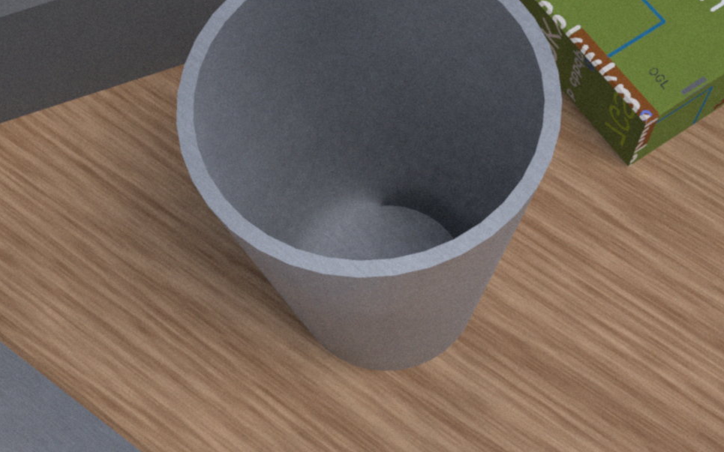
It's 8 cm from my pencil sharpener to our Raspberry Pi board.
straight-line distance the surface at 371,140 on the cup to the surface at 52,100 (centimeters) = 10.4
